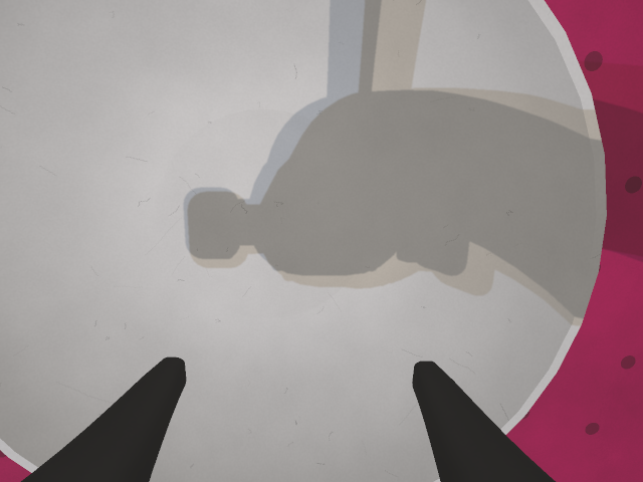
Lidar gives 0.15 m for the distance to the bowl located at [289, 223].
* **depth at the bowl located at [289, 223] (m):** 0.15
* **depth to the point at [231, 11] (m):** 0.12
